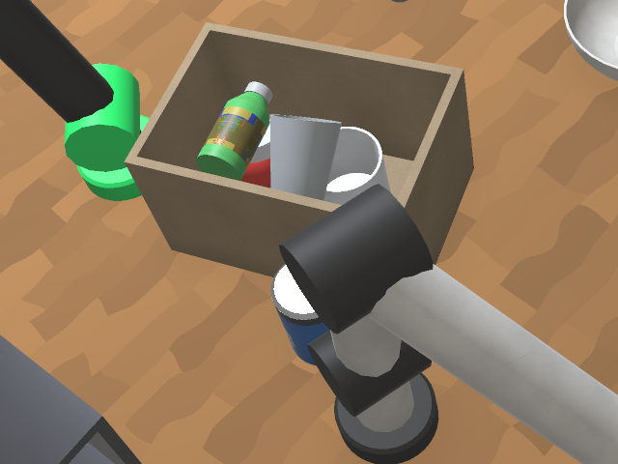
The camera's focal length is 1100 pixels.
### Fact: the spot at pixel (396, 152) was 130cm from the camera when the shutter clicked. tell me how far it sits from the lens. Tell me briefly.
From what you told me, 130cm.

